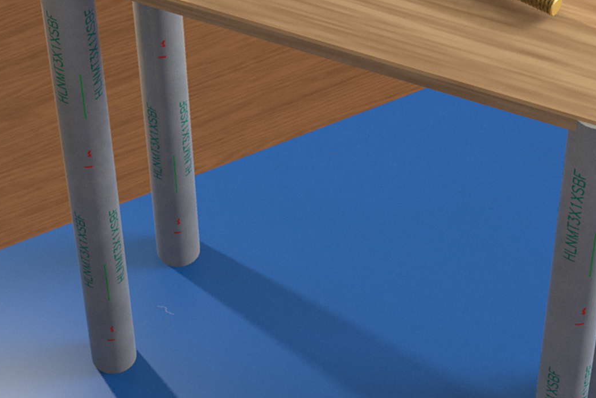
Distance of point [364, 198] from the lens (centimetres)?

approximately 106 cm

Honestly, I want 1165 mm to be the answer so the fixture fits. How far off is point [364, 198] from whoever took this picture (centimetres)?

approximately 106 cm

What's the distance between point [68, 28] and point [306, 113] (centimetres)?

approximately 147.8 cm

